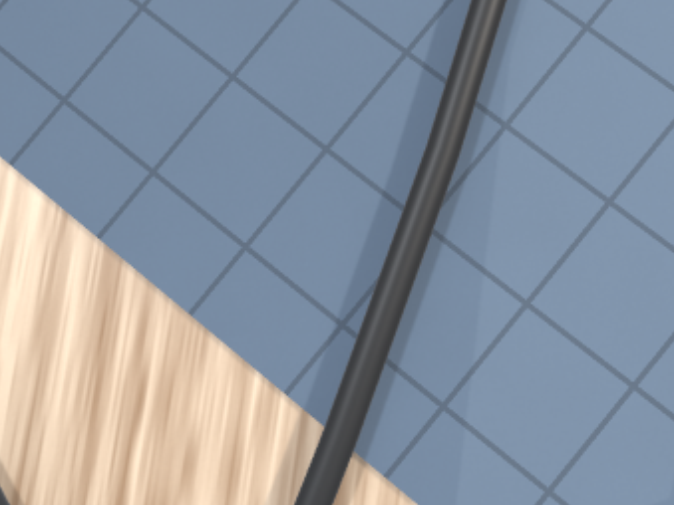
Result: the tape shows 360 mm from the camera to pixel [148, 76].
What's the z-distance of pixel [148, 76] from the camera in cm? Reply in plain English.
Based on your figure, 36cm.
